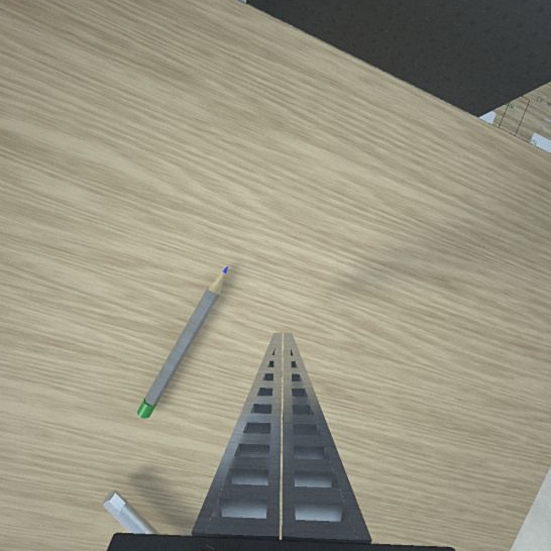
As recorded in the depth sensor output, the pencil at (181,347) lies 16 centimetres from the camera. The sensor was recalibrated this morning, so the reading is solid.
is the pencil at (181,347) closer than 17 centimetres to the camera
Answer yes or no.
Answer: yes
